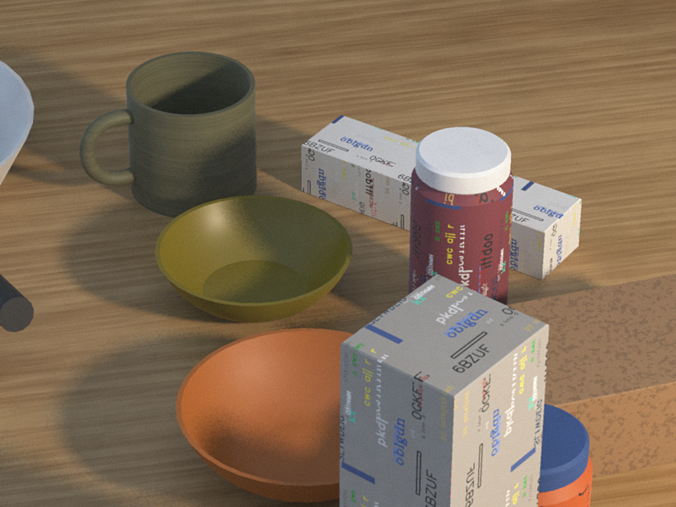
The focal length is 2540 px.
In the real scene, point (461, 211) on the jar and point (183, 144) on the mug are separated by 23 centimeters, point to point.
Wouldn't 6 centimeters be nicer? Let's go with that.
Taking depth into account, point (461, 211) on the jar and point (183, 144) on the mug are 23 centimeters apart.
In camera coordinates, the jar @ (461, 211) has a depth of 150 centimeters.
